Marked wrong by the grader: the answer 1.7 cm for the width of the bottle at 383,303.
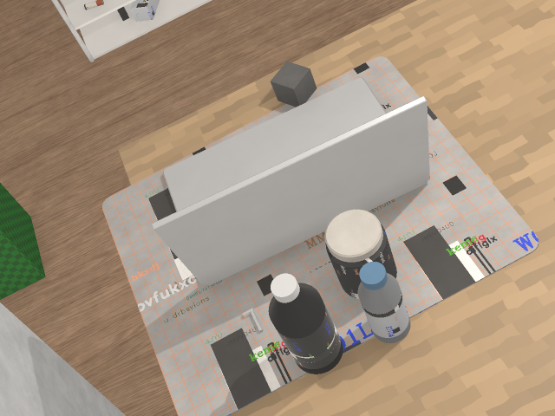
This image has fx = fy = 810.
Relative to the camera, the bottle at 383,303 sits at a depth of 92.9 cm.
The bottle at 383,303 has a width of 4.7 cm.
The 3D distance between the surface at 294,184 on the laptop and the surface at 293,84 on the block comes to 31.8 cm.
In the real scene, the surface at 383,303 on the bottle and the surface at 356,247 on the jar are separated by 7.9 cm, point to point.
